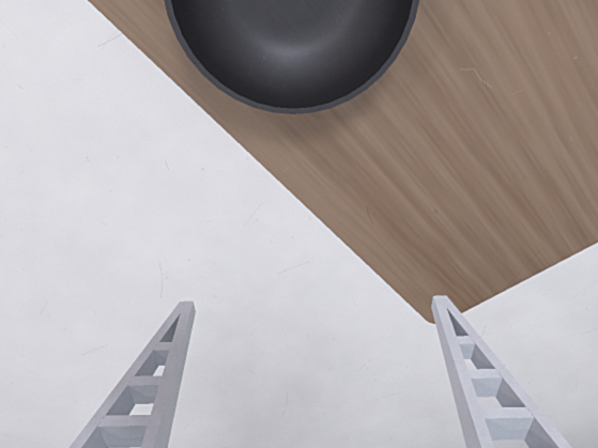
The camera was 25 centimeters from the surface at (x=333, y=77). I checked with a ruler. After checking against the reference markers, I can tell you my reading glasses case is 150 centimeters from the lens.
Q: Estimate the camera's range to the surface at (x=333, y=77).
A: The distance from the camera to the surface at (x=333, y=77) is 25 centimeters.
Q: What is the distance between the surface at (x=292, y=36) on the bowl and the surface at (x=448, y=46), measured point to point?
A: The segment joining the surface at (x=292, y=36) on the bowl and the surface at (x=448, y=46) has a length of 8.1 centimeters.
